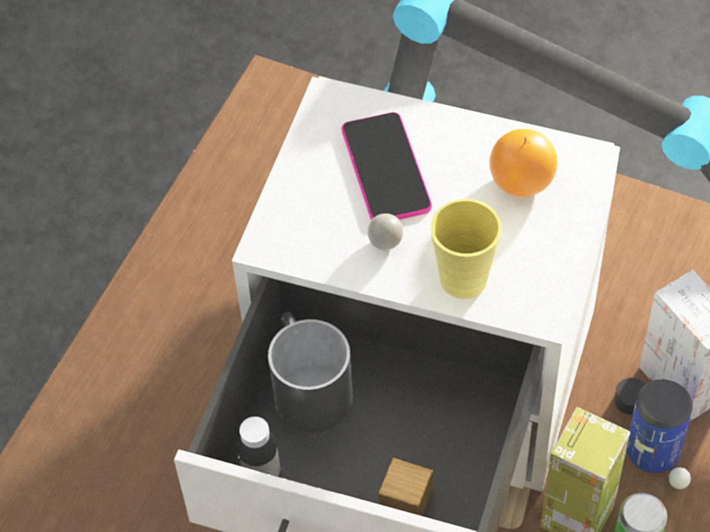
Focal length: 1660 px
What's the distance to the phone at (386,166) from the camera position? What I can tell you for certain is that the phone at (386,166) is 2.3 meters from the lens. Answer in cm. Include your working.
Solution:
Depth ≈ 230.0 cm (as stated)
Answer: 230.0 cm
